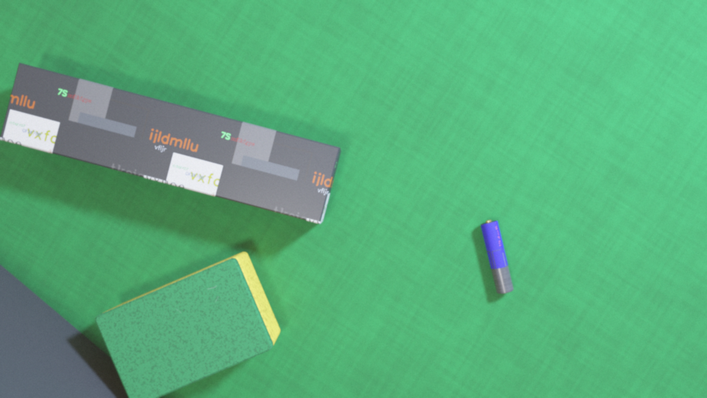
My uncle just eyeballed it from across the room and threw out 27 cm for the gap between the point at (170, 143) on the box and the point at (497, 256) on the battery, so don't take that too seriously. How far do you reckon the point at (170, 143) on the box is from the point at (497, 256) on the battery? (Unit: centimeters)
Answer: 20.4 cm.
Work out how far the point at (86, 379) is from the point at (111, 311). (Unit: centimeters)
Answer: 4.1 cm.
